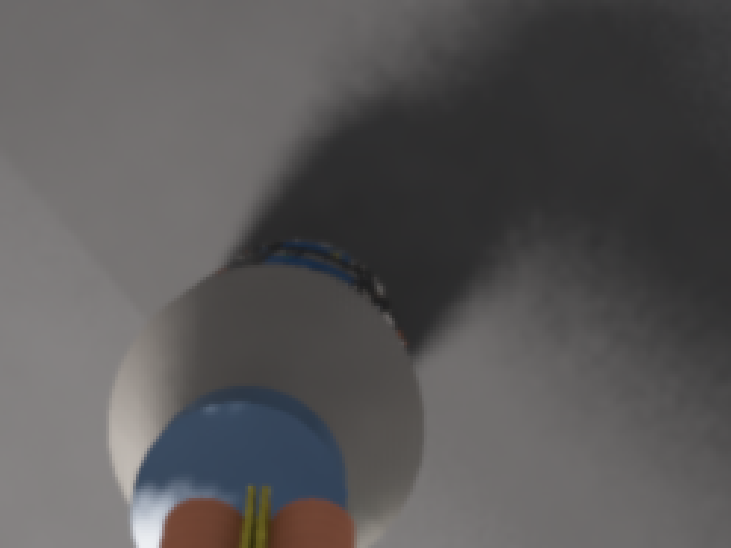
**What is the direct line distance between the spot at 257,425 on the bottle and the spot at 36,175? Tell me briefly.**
19.4cm

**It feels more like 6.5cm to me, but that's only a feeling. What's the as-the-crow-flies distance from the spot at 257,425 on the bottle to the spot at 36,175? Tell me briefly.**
About 19.4cm, straight-line.

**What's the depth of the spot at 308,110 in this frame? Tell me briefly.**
Approximately 32.7cm.

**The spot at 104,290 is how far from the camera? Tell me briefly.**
Somewhere near 33cm.

